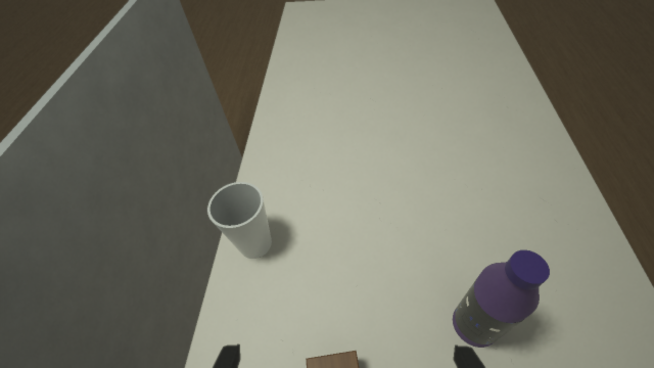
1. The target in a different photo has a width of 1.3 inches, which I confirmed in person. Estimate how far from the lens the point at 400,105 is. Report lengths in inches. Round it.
26 inches
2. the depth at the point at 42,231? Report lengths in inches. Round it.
22 inches
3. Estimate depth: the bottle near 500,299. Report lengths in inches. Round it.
12 inches
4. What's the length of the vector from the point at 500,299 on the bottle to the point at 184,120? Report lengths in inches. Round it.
39 inches
